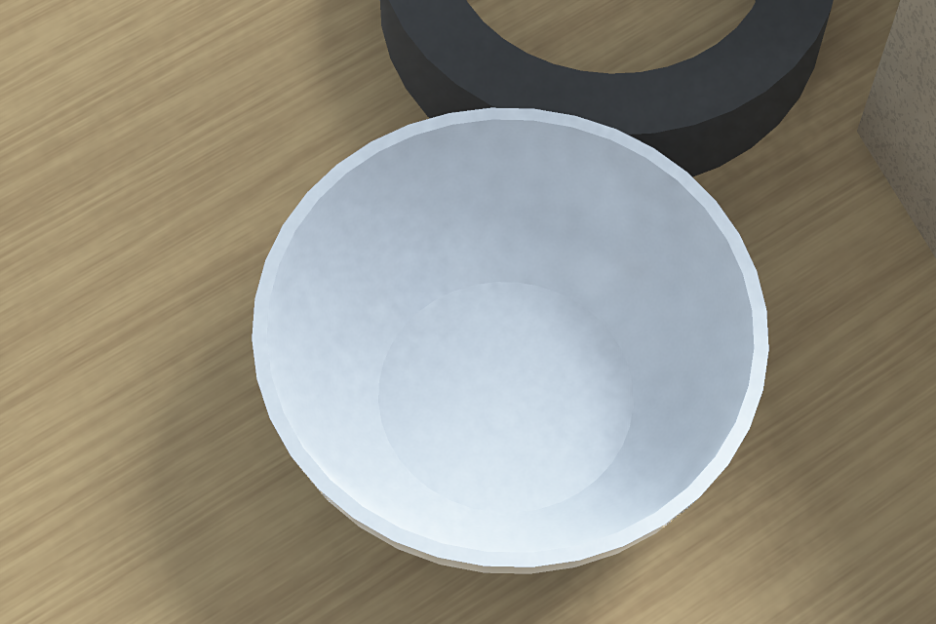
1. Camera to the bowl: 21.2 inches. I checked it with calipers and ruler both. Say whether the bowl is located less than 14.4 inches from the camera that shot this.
no
